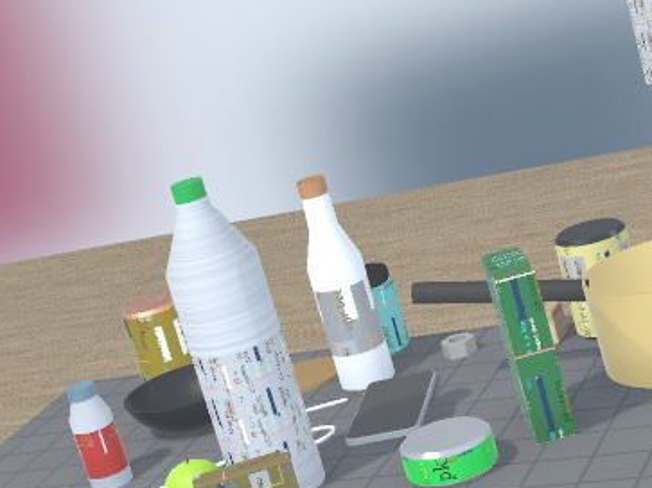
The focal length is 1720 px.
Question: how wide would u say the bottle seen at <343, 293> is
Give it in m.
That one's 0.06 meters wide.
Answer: 0.06

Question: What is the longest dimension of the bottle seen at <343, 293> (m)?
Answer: 0.24

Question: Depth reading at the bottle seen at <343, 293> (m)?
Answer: 1.85

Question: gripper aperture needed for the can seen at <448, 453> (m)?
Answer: 0.08

